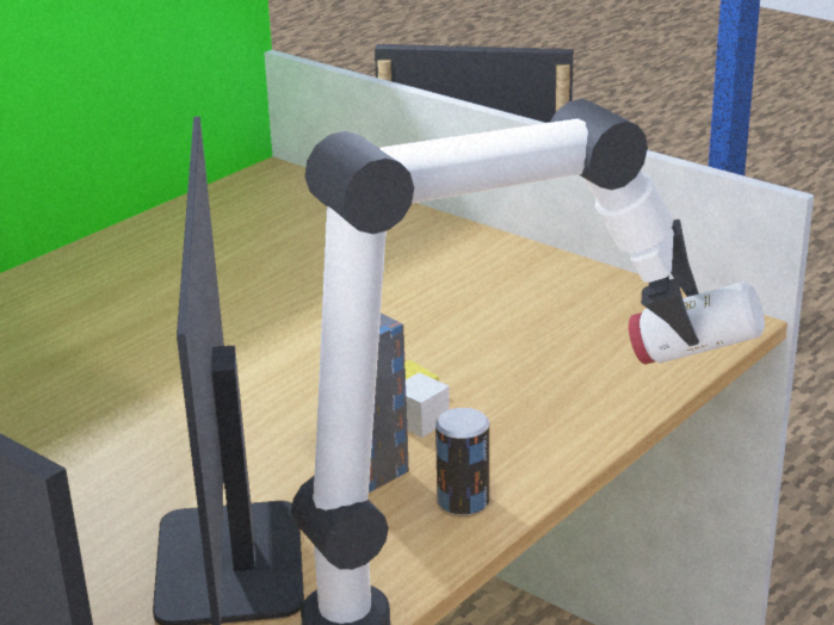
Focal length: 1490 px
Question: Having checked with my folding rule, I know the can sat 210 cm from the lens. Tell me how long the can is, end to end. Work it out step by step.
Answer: Depth = 210.0 cm (from the question)
Opposite edges: (461, 408), (463, 515)
Span in the image = sqrt((463 - 461)**2 + (515 - 408)**2) = 107 px
Real span = depth * span in the image / focal length = 210.0 * 107 / 1490 = 15.1 cm
